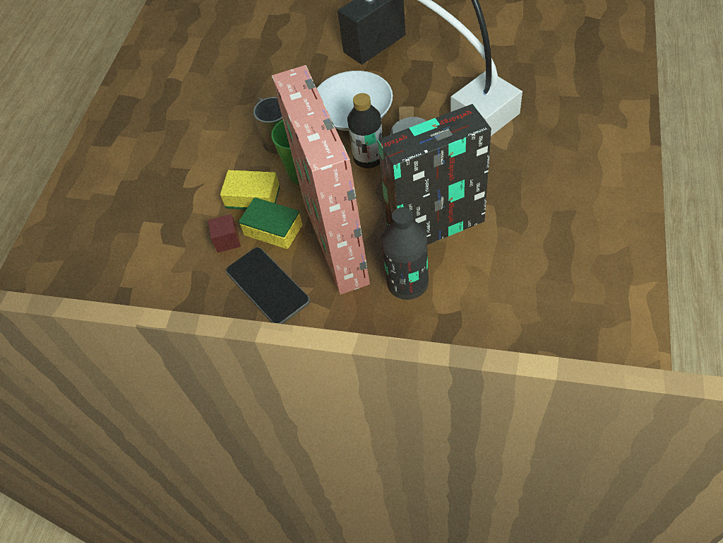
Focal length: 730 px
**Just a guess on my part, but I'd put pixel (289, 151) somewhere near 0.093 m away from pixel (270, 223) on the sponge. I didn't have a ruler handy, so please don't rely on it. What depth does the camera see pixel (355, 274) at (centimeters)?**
I'd estimate 116.2 cm.

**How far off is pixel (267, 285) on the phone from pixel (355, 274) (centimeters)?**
That's roughly 15.4 cm.

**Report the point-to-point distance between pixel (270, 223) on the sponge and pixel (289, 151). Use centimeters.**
It comes to 12.7 cm.

